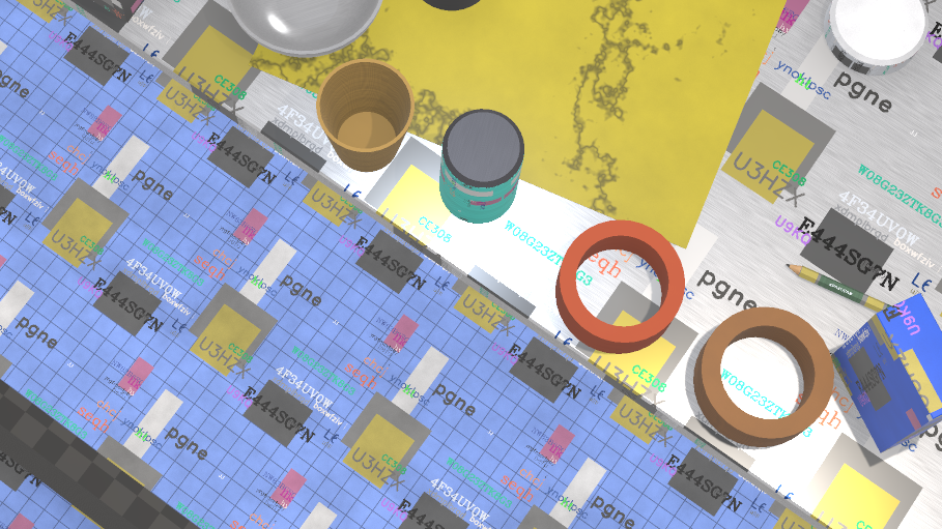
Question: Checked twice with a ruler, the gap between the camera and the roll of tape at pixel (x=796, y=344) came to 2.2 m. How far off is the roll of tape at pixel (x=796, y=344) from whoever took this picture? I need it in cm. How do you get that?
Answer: Depth: about 220.0 cm, as given
There's nothing to calculate: the depth is 220.0 cm.
